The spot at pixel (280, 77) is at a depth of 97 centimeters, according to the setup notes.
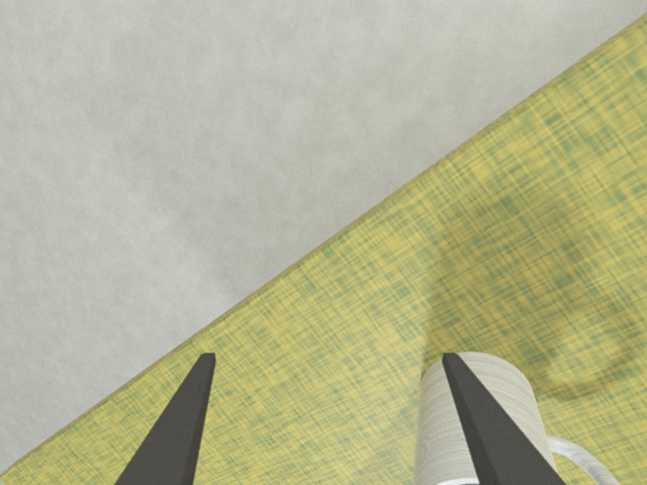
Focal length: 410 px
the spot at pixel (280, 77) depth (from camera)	97 centimeters
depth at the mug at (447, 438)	18.6 centimeters
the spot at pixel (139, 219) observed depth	121.2 centimeters
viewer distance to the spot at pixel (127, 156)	115.1 centimeters
